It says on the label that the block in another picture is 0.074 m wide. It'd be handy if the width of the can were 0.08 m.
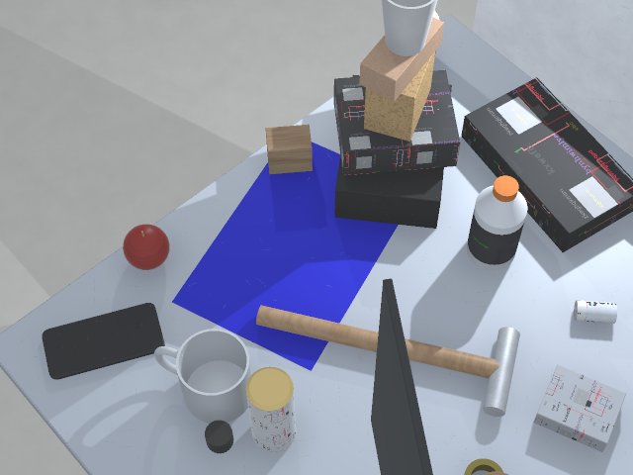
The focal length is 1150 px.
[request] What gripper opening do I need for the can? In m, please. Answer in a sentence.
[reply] The width across the can works out to 0.05 m.
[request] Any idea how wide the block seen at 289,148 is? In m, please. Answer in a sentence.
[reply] Edge to edge, the block seen at 289,148 spans 0.06 m.
